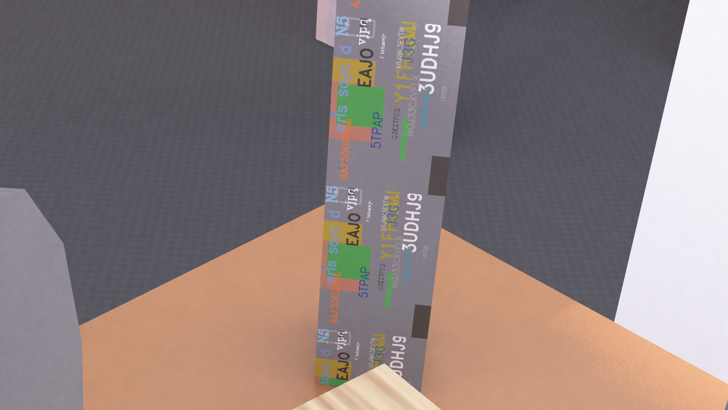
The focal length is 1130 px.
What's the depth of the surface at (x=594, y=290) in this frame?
173.5 cm.
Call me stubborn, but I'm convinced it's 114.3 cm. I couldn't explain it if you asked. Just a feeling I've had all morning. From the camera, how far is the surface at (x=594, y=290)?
173.5 cm.
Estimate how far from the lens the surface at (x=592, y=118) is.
222.6 cm.
